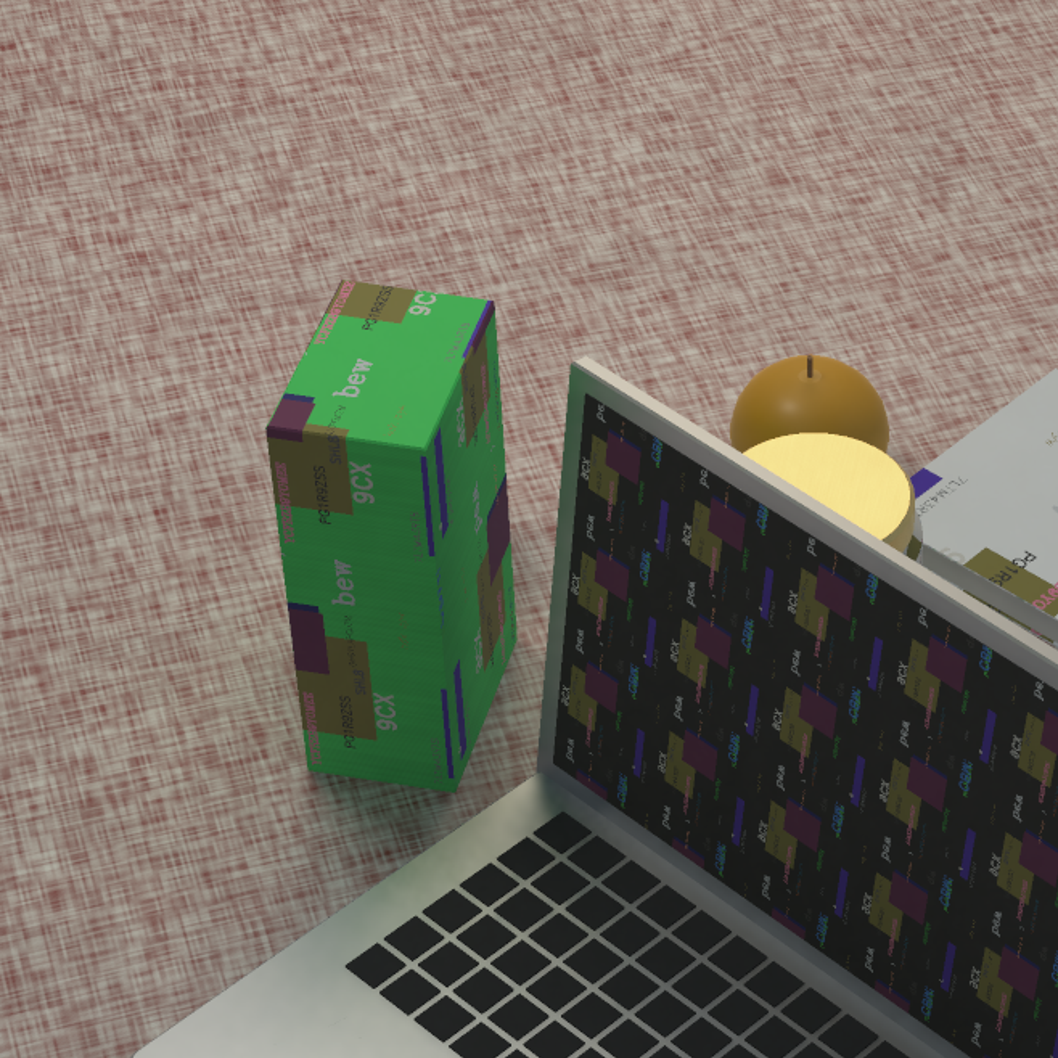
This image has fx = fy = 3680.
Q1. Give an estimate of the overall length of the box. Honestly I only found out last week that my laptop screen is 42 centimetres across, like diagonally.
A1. approx. 20 centimetres

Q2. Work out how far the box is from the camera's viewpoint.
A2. approx. 137 centimetres

